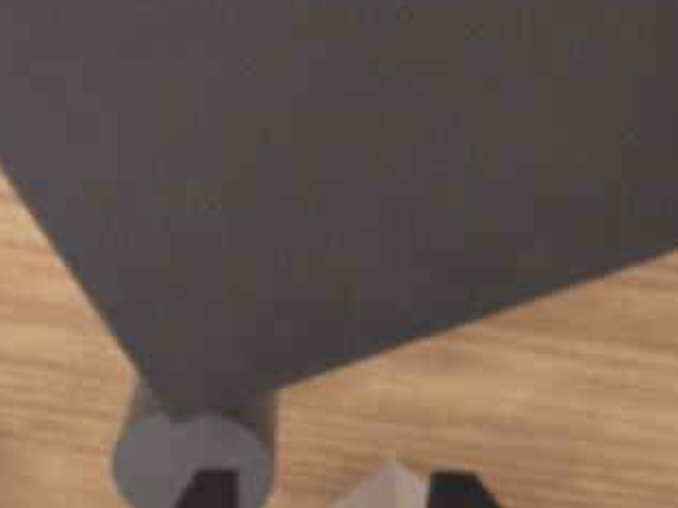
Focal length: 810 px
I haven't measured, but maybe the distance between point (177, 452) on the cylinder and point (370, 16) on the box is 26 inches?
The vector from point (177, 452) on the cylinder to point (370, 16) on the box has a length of 3 inches.
